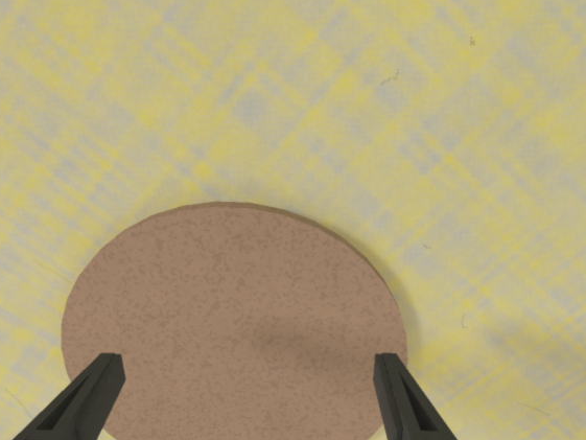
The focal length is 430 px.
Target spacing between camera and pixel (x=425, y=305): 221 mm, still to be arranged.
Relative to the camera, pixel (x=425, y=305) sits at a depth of 123 mm.
